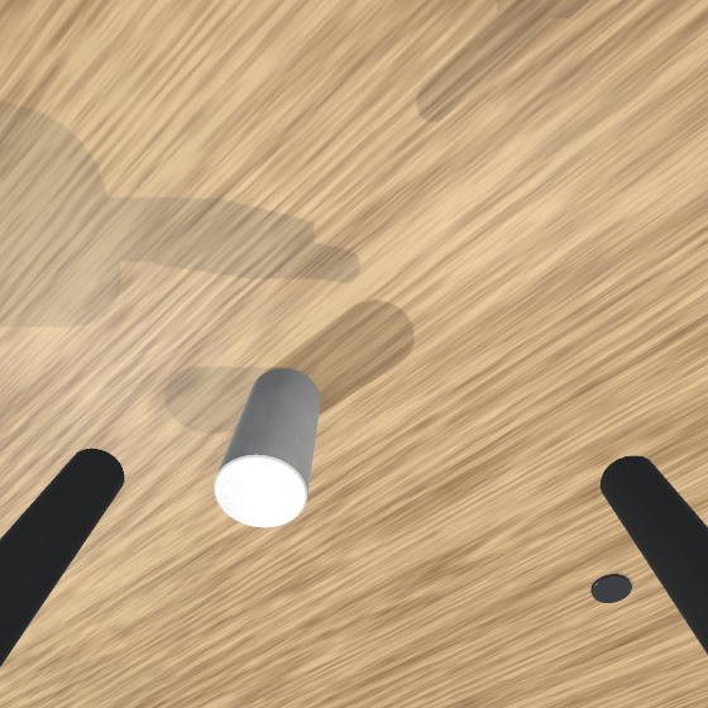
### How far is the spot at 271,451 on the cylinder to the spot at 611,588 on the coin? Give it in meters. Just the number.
0.242

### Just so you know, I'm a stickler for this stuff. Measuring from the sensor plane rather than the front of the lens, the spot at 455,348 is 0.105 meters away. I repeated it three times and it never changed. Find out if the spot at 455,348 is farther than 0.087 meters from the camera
Yes

